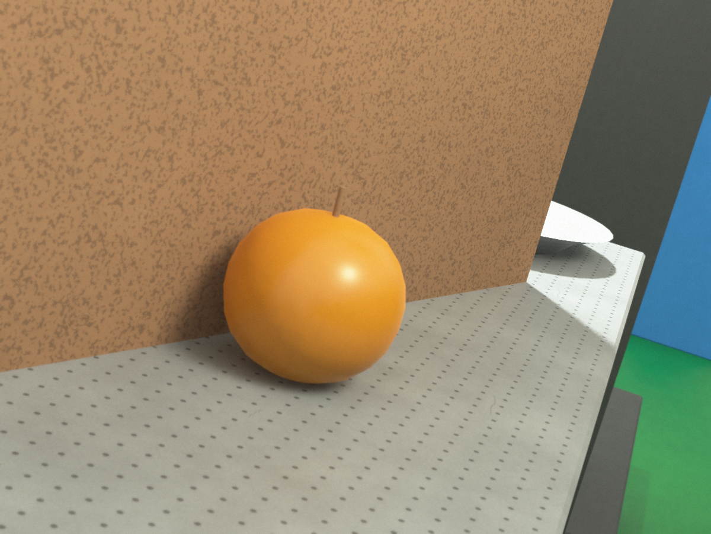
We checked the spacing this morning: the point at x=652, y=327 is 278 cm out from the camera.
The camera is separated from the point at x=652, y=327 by 278 cm.
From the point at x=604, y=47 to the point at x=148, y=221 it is 52 cm.
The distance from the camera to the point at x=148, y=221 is 30 cm.
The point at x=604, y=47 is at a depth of 76 cm.
